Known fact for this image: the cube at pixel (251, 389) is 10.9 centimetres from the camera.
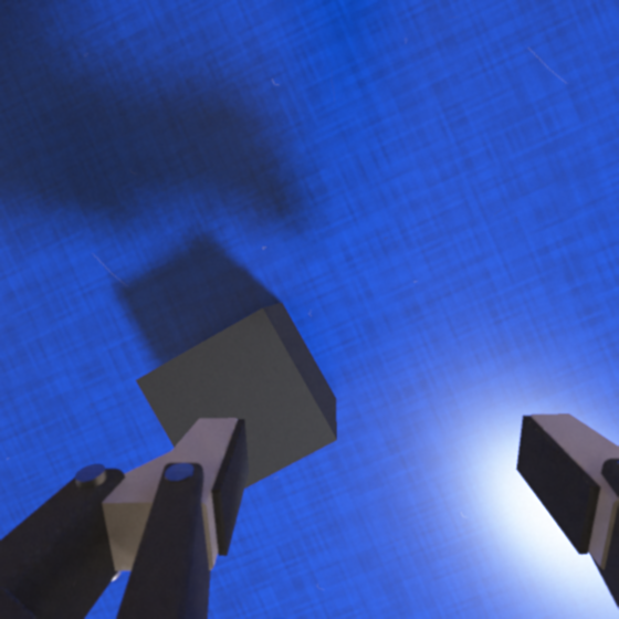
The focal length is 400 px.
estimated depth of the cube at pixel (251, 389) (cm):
10.9
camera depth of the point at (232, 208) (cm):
14.8
